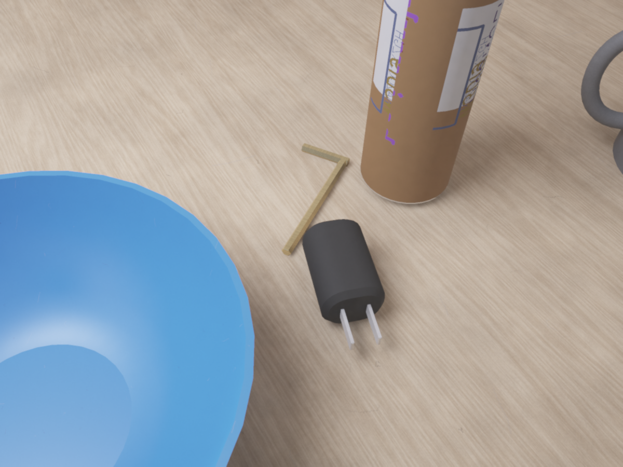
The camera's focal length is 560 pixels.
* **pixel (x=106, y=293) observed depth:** 0.26 metres
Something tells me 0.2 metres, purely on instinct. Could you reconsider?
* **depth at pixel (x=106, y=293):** 0.26 metres
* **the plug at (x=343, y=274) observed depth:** 0.26 metres
